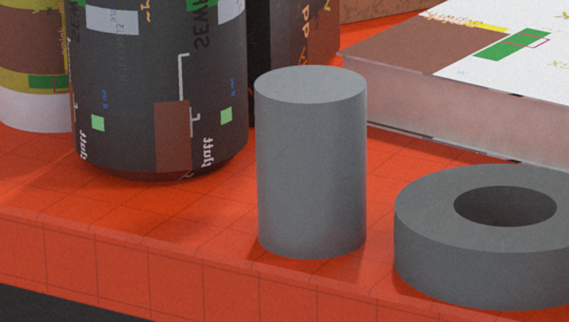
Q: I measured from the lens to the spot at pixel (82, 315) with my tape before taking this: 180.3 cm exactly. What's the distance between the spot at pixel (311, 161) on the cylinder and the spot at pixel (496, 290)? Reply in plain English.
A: The distance from the spot at pixel (311, 161) on the cylinder to the spot at pixel (496, 290) is 8 cm.
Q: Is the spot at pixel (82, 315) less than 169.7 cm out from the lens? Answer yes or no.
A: No
